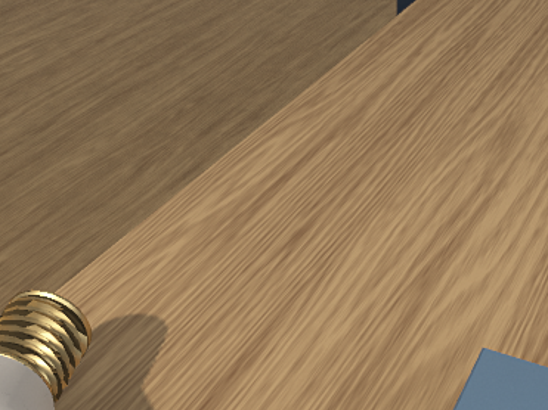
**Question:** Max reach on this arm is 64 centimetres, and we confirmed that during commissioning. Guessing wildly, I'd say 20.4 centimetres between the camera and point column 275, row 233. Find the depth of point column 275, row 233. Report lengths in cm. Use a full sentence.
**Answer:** The camera is separated from point column 275, row 233 by 29.5 cm.

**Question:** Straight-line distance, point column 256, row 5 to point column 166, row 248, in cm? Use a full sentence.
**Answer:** The Euclidean distance from point column 256, row 5 to point column 166, row 248 measures 267.8 cm.

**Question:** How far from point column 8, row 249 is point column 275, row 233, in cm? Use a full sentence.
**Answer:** Between point column 275, row 233 and point column 8, row 249, the distance is 147.2 cm.

